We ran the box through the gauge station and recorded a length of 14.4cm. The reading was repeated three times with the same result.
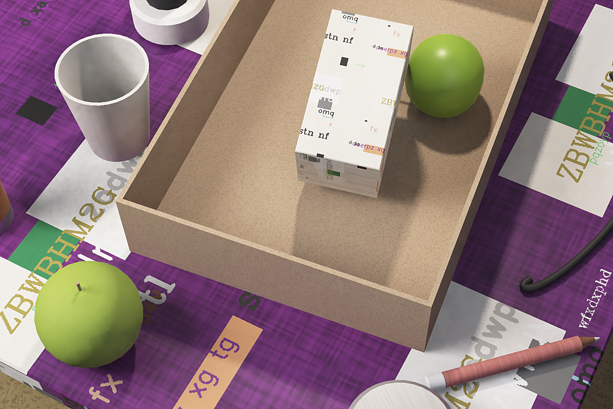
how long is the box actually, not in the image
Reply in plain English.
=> 14.4cm, going by the figure you gave.
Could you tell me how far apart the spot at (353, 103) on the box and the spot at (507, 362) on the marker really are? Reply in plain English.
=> I get 23.7cm.
